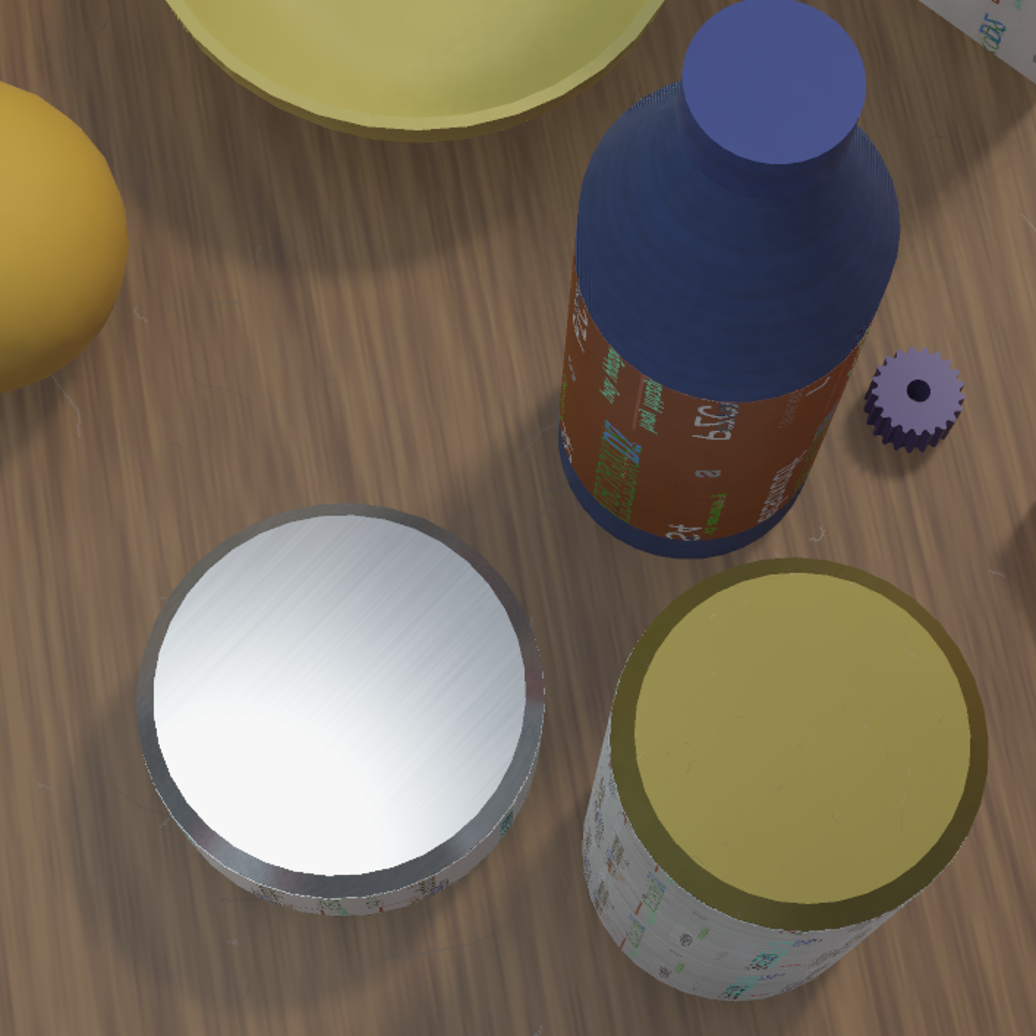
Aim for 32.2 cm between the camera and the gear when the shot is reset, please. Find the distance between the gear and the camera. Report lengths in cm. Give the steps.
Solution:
Actual size ≈ 2.1 cm
Edges: (872, 379), (955, 420)
Apparent size = √((955 − 872)² + (420 − 379)²) = 93 px
Focal length ≈ 2330 px
Depth = focal length × actual size ÷ apparent size = 2330 × 2.1 ÷ 93 = 52.6 cm
